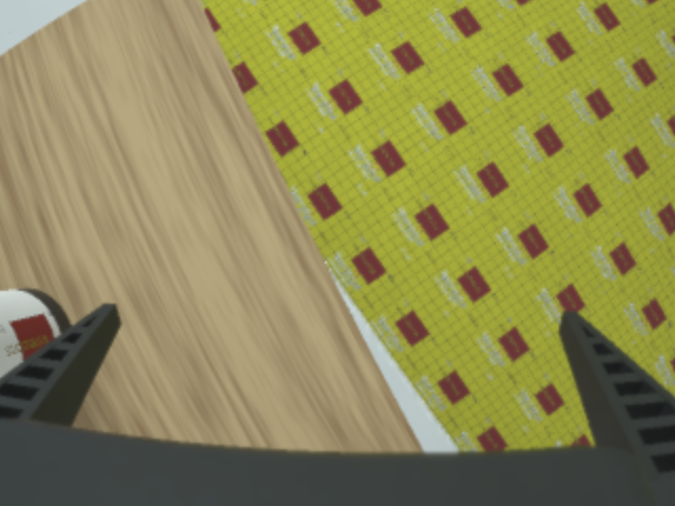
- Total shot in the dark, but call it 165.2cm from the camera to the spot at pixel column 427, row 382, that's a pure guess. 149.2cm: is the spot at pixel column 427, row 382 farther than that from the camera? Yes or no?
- no
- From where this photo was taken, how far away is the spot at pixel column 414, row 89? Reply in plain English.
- Close to 118.8cm.
